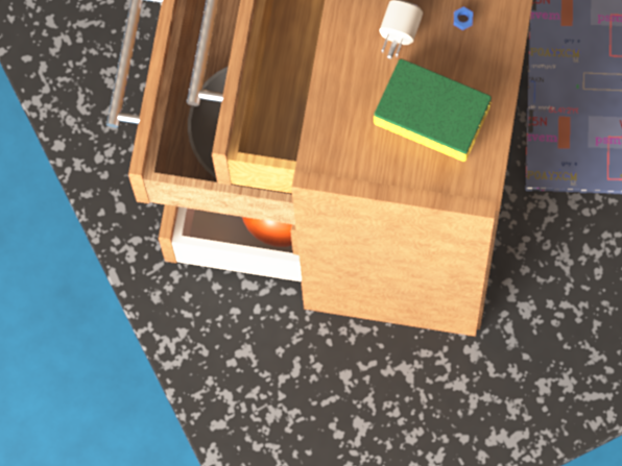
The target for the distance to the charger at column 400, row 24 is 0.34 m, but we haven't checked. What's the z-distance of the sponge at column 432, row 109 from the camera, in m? Approx. 2.39 m.
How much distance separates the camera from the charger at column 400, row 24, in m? Approx. 2.42 m.
